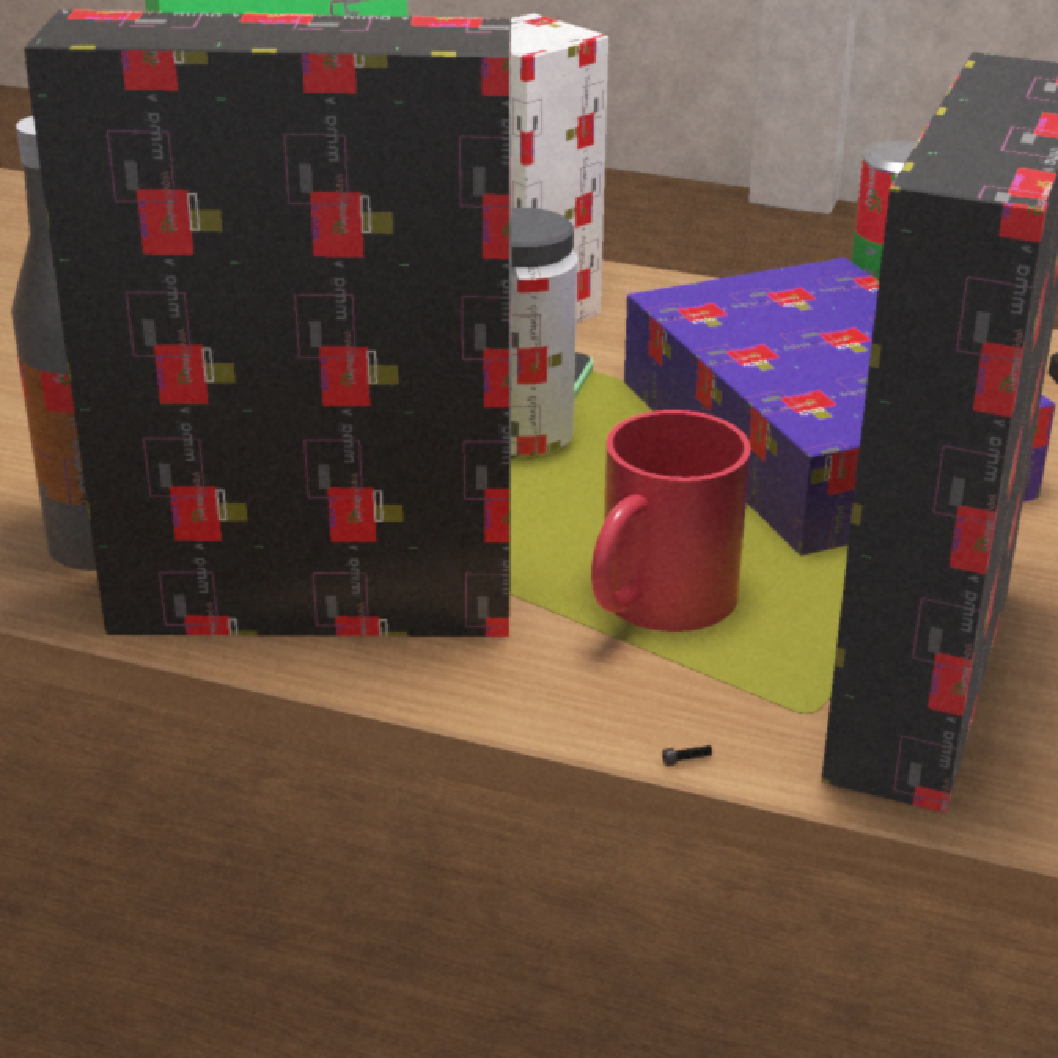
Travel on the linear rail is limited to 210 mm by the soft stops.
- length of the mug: 112 mm
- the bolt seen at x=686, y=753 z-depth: 775 mm
